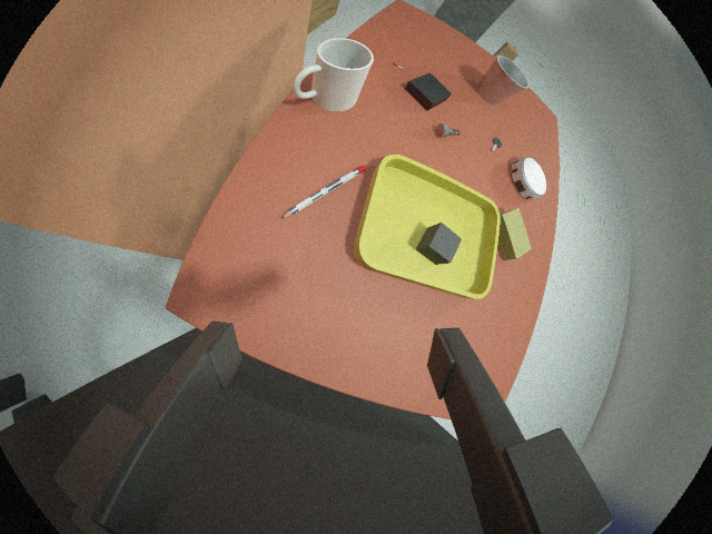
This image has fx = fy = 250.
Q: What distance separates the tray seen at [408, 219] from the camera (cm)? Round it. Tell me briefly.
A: 33 centimeters or so.
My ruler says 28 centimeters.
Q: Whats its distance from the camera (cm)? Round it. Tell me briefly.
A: According to the information above, 28 centimeters.
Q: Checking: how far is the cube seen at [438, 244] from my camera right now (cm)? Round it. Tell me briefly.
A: Depth: 25 centimeters.
